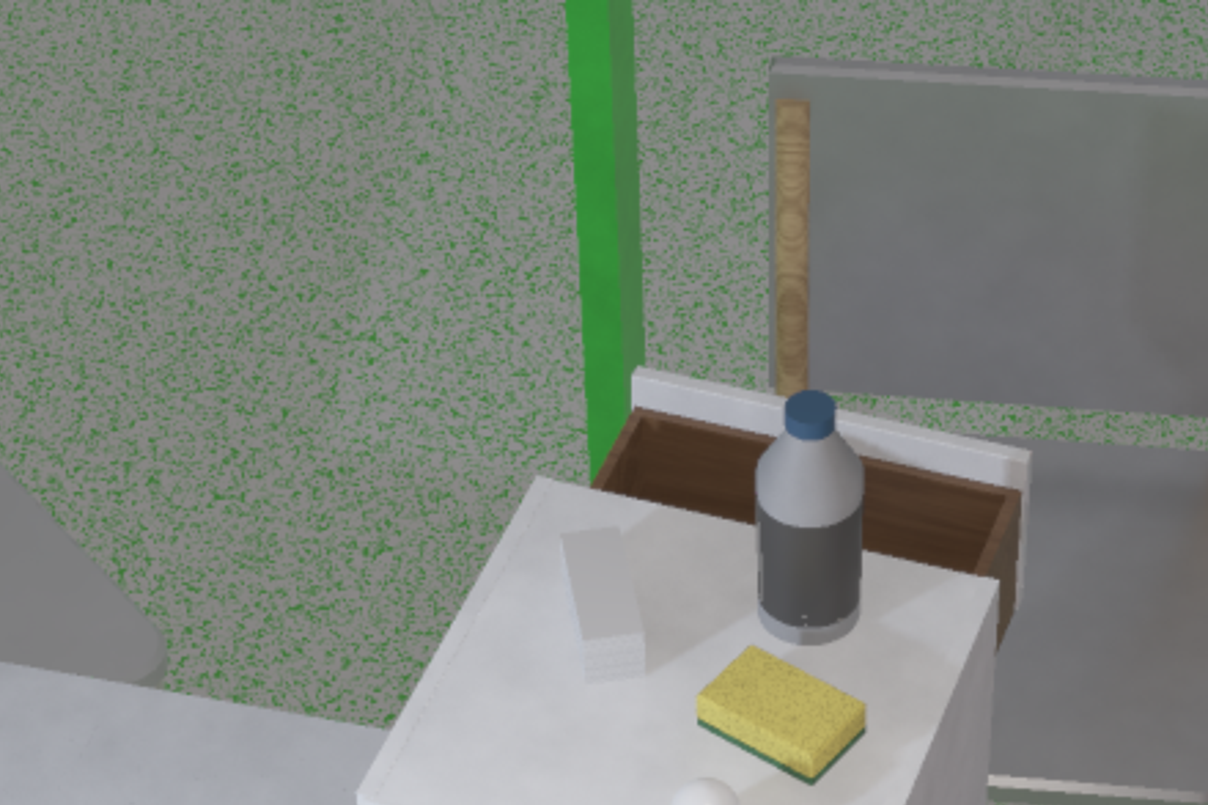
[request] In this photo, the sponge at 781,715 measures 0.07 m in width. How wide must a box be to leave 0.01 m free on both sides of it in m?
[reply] 0.09 m
